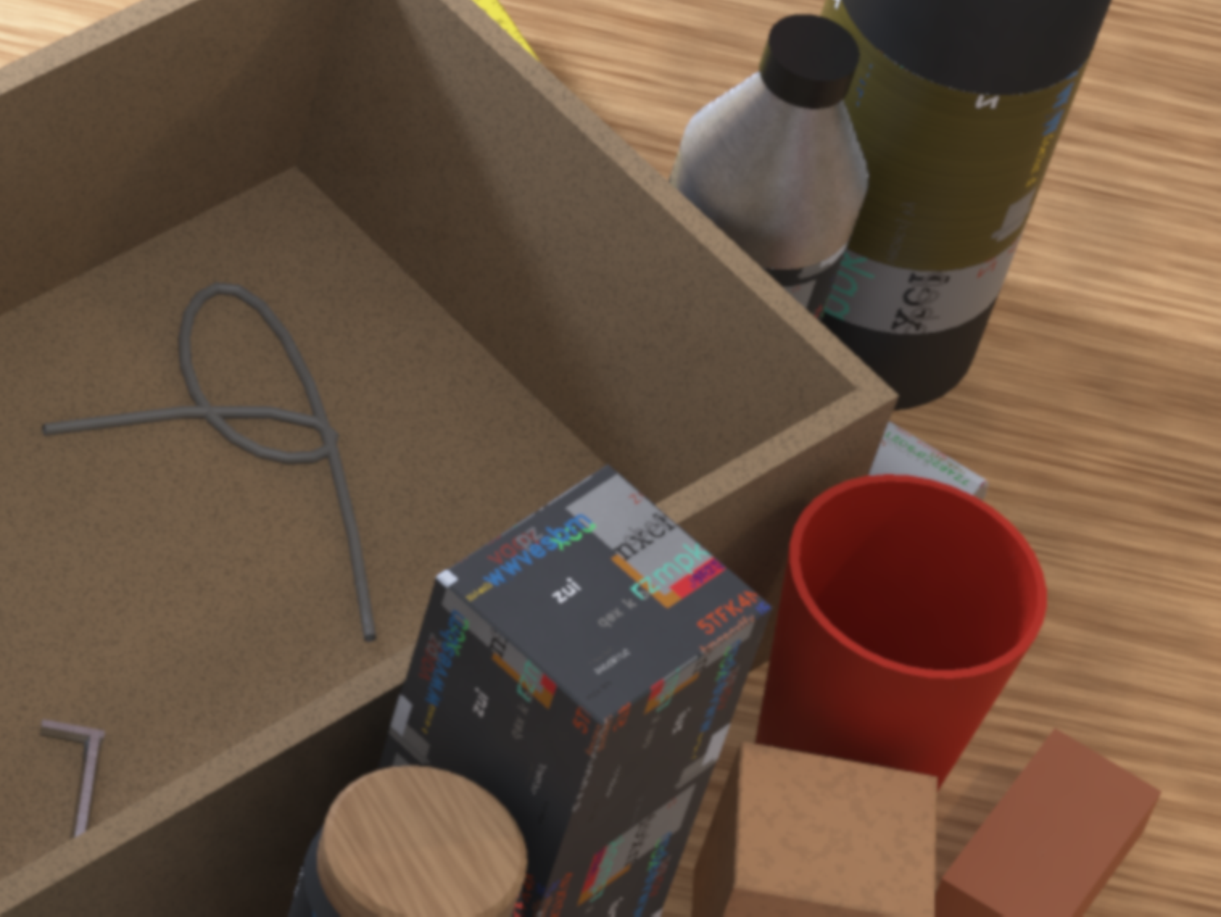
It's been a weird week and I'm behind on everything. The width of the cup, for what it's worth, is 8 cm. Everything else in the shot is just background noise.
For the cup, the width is 8 cm.
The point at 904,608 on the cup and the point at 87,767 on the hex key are 28 cm apart.
